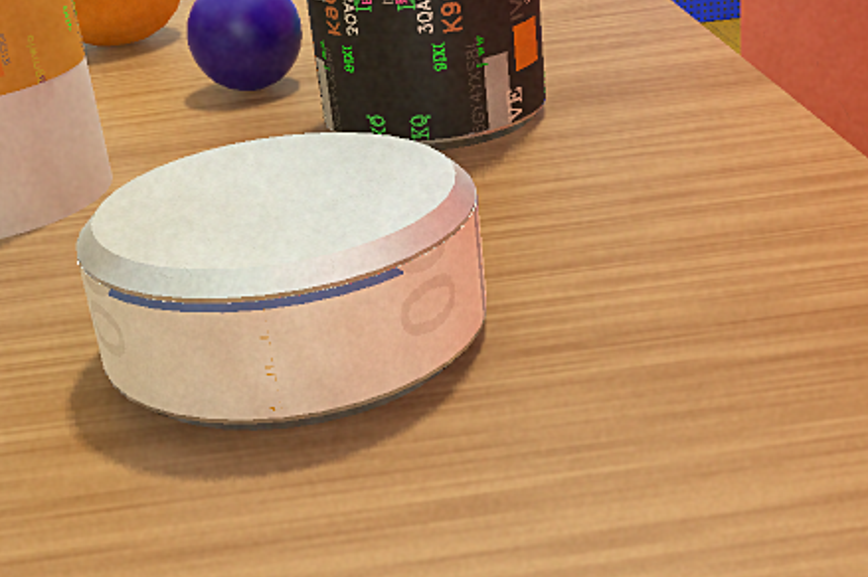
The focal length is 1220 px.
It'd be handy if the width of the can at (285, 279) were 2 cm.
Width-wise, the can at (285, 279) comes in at 8 cm.
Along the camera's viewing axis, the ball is 44 cm out.
